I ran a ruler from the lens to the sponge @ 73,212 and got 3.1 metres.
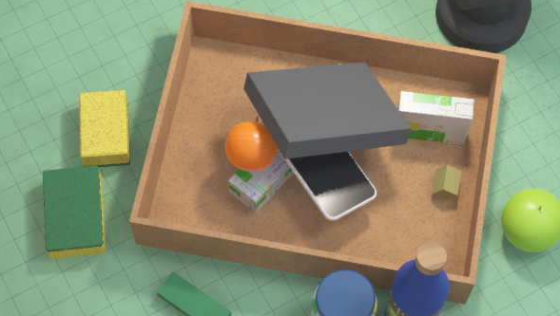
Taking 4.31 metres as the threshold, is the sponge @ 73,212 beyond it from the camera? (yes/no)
No

